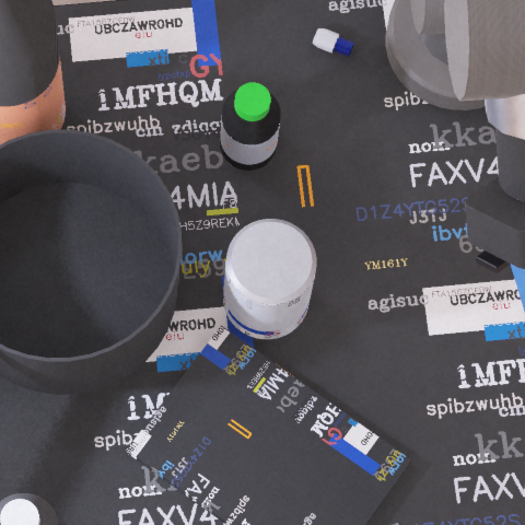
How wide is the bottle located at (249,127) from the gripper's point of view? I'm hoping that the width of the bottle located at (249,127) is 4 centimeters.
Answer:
5 centimeters
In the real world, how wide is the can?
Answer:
7 centimeters
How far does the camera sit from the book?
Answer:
185 centimeters
